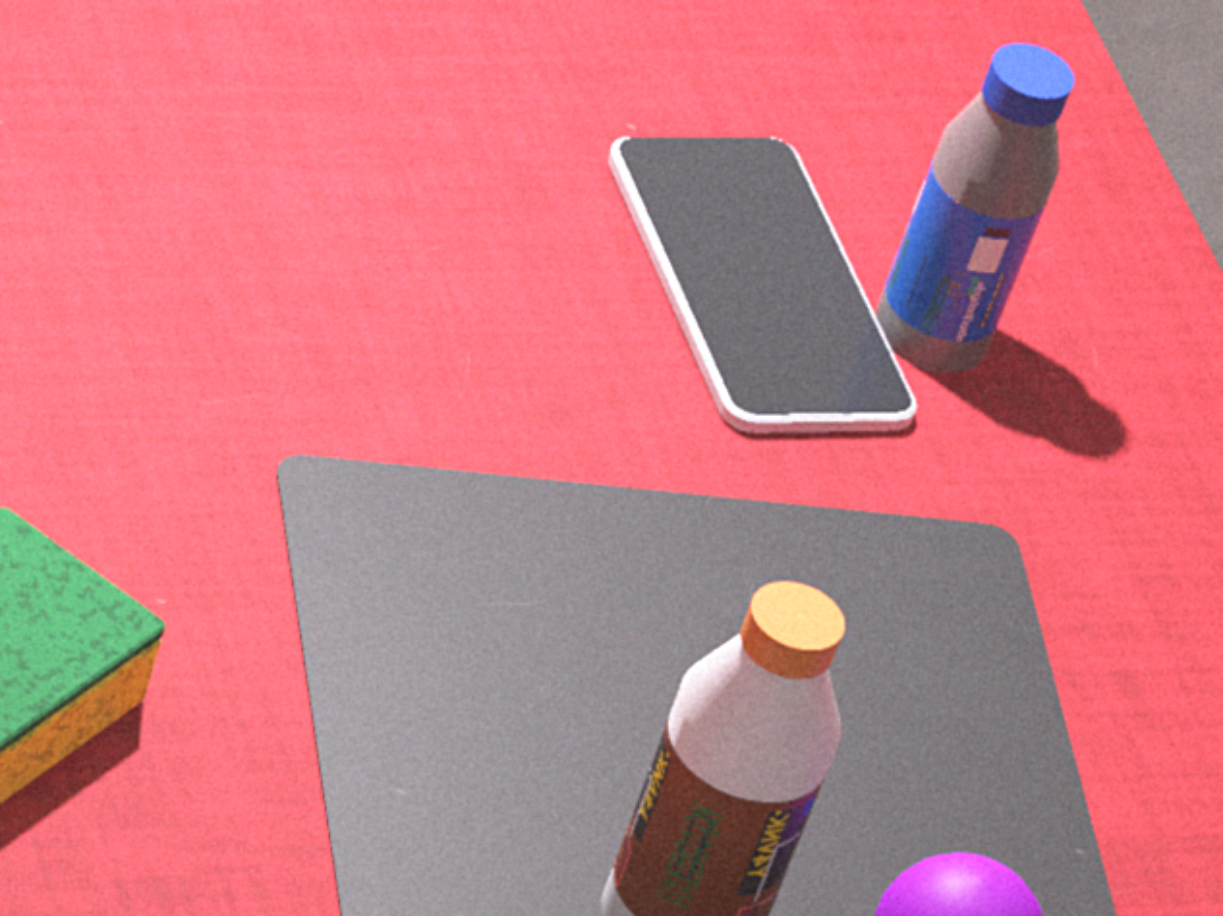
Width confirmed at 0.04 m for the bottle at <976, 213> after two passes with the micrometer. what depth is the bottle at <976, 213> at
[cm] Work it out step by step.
Actual size ≈ 4.0 cm (given)
Endpoints: (924, 185), (1036, 229)
Size in pixels = sqrt((1036 - 924)^2 + (229 - 185)^2) = 120 px
Focal length ≈ 6330 px
Distance = focal length * actual size / size in pixels = 6330 * 4.0 / 120 = 211.0 cm
